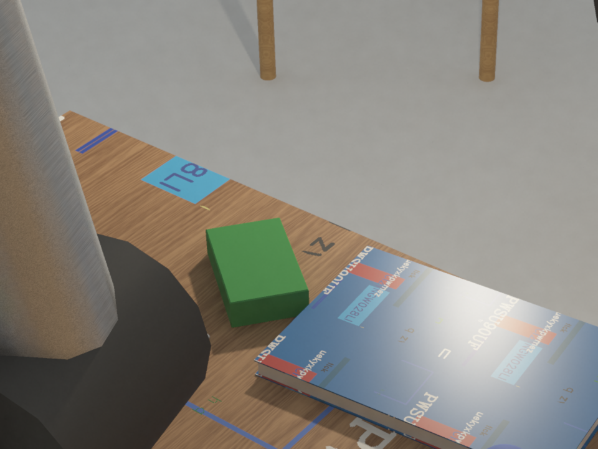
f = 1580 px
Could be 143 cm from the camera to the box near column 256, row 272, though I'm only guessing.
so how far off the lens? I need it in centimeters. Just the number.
110
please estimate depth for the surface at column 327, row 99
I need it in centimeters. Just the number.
269
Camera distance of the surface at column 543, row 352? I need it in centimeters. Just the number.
104
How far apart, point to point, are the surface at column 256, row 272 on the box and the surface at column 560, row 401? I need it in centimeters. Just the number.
23
